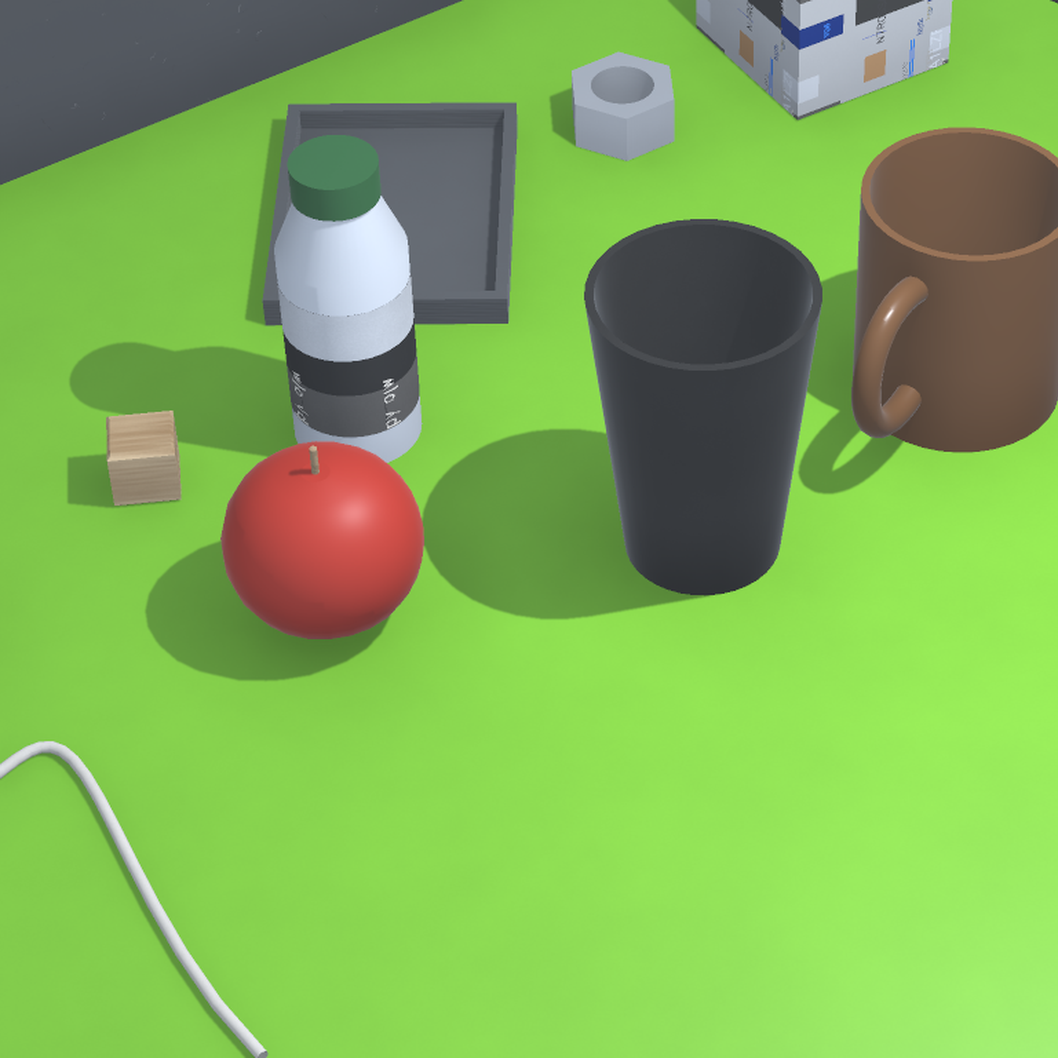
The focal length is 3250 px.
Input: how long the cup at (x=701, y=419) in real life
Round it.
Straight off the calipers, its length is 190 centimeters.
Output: About 12 centimeters, going by the photo. Is 190 centimeters a typo?
